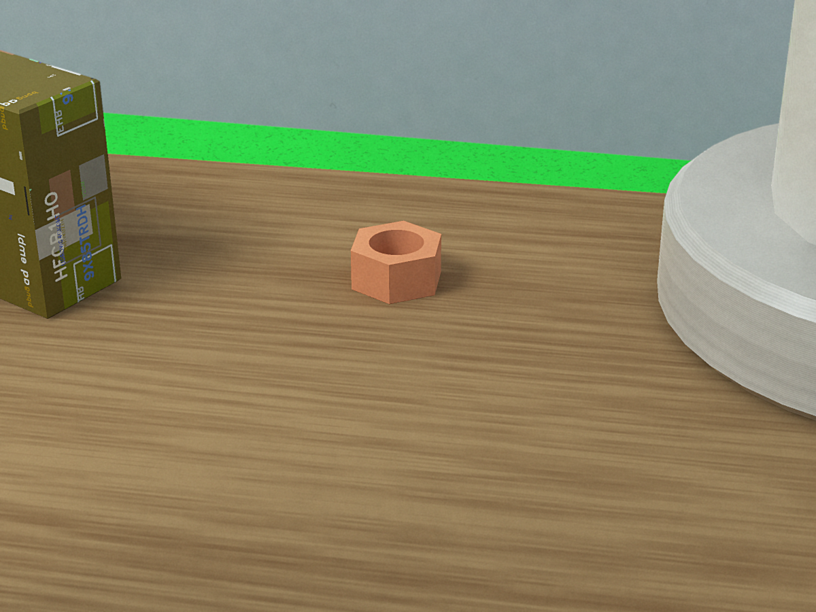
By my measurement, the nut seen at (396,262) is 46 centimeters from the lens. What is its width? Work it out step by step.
Distance ≈ 46.0 cm (from the question)
Edges: (351, 262), (440, 262)
Apparent size = 440 - 351 = 89 px
Focal length ≈ 1520 px
Physical size = distance · apparent size / focal length = 46.0 · 89 / 1520 = 2.7 cm
